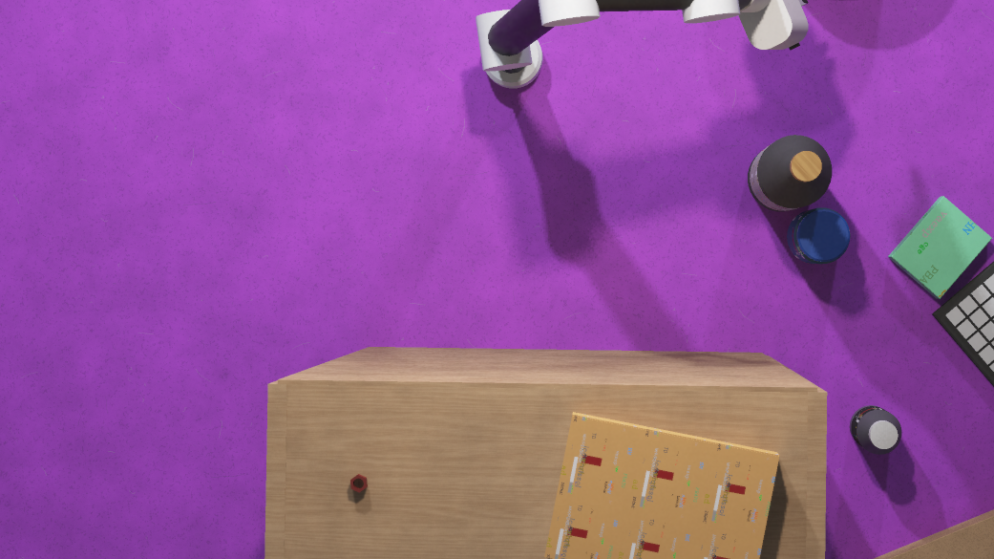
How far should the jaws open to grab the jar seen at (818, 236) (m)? The span of the jar seen at (818, 236) from edge to edge is 0.07 meters.
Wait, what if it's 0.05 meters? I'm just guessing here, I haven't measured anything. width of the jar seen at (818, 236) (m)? The true width of the jar seen at (818, 236) is 0.07 meters.
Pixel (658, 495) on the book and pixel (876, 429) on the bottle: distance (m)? The Euclidean distance from pixel (658, 495) on the book to pixel (876, 429) on the bottle measures 0.58 meters.
